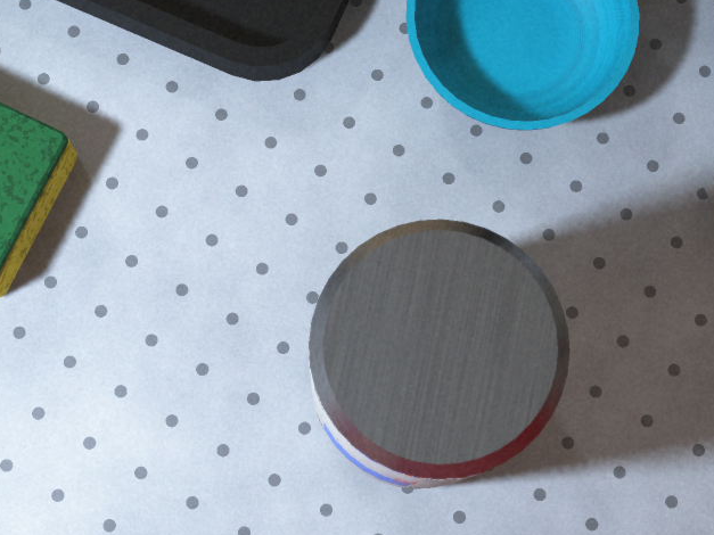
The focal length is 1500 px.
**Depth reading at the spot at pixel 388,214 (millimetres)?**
538 mm

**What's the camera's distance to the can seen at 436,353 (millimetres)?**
419 mm

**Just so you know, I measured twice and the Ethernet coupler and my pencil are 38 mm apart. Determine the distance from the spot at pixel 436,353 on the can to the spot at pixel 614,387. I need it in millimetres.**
131 mm

